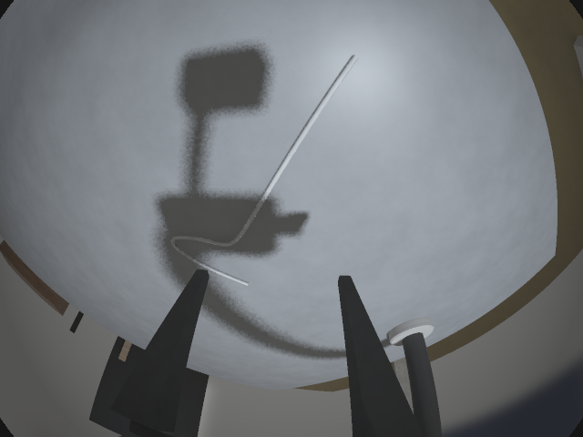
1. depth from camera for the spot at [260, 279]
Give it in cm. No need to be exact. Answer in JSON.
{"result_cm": 25}
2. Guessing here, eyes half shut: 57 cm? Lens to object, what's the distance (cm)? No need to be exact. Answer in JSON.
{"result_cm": 25}
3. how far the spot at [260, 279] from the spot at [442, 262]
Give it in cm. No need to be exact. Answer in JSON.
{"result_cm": 23}
